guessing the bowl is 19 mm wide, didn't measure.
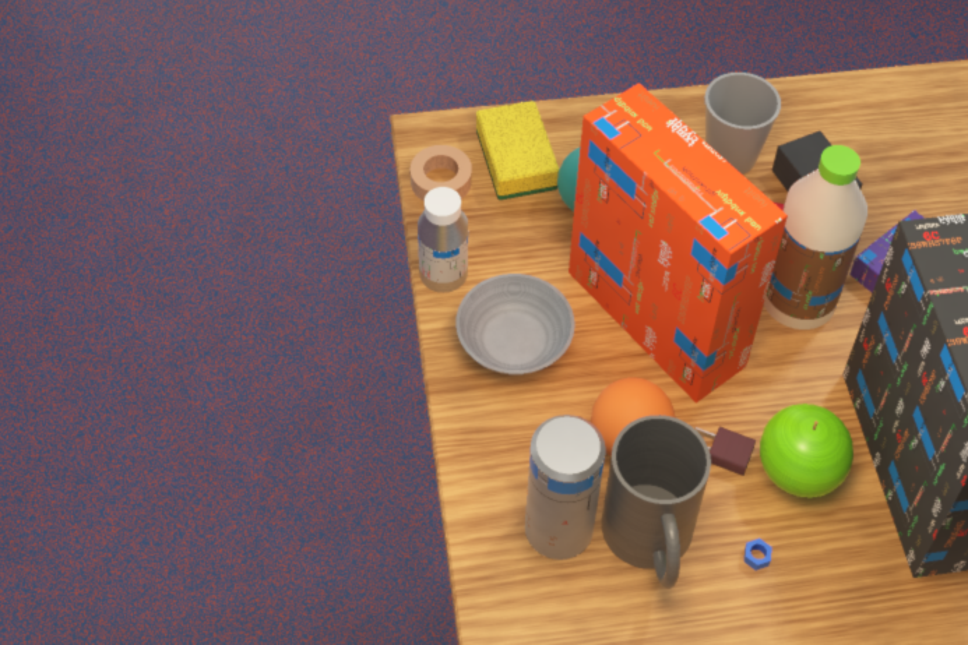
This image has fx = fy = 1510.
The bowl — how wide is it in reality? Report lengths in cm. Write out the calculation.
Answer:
Distance from the camera ≈ 126.4 cm
Opposite edges: (456, 323), (573, 323)
Size in pixels = 573 - 456 = 117 px
Real size = distance from the camera * size in pixels / focal length = 126.4 * 117 / 1510 = 9.8 cm
